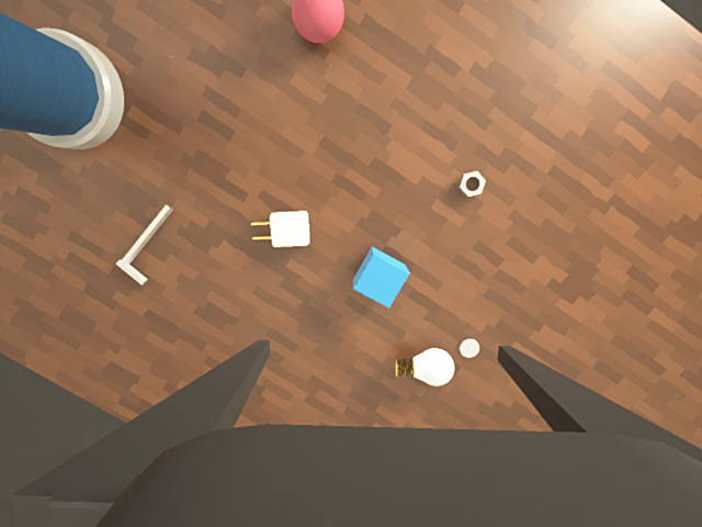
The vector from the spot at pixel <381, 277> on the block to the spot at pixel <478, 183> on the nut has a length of 11.7 cm.
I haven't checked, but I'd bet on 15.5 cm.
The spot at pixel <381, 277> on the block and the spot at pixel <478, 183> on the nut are 11.7 cm apart.
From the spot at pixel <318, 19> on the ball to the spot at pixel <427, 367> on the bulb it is 29.2 cm.
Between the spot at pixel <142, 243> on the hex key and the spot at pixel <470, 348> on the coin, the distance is 32 cm.
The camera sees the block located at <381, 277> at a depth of 30.7 cm.
